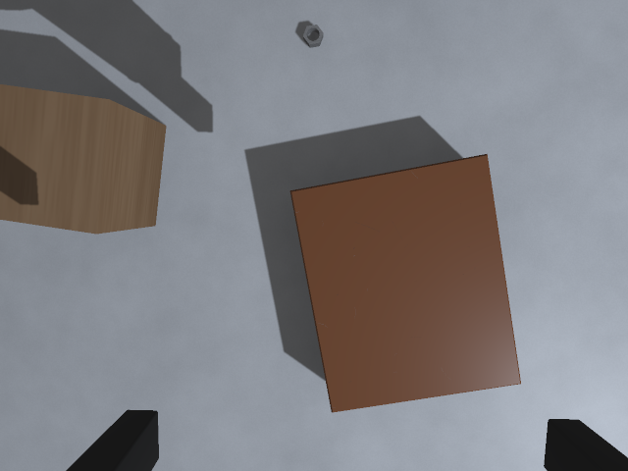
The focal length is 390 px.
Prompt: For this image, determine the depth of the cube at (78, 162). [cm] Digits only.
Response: 16.9

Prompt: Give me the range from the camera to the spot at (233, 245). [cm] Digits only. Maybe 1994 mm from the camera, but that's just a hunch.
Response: 22.9

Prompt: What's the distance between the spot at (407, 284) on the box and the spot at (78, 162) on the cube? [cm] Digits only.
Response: 16

